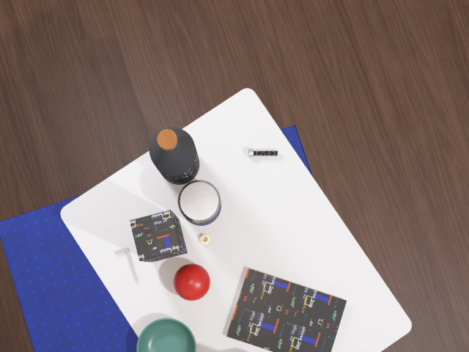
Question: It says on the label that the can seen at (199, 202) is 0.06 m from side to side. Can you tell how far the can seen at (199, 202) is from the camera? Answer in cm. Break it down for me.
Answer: Physical span = 6.0 cm (from the question)
Opposite edges: (184, 186), (215, 218)
Span in pixels = sqrt((215 - 184)^2 + (218 - 186)^2) = 45 px
Focal length: about 830 px
Distance = focal length * physical span / span in pixels = 830 * 6.0 / 45 = 110.7 cm
